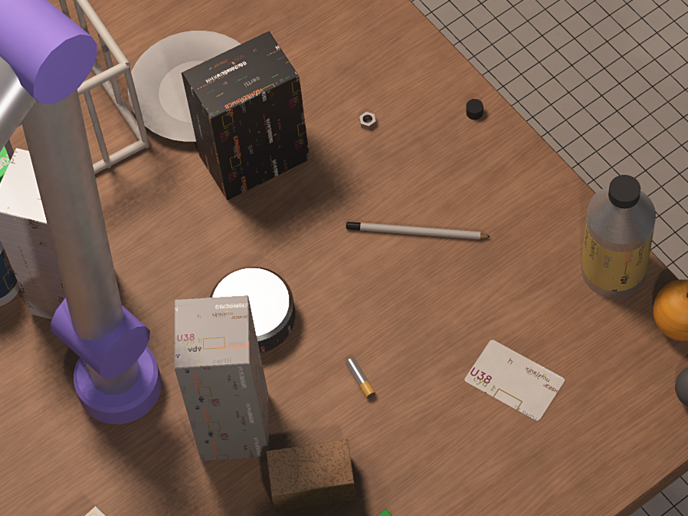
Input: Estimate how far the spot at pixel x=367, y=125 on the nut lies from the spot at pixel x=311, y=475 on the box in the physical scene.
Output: 0.42 metres
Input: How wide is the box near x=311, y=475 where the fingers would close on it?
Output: 0.08 metres
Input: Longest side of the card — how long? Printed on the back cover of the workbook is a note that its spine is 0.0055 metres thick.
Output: 0.09 metres
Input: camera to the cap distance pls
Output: 2.12 metres
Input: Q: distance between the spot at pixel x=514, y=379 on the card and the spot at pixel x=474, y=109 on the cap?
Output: 0.31 metres
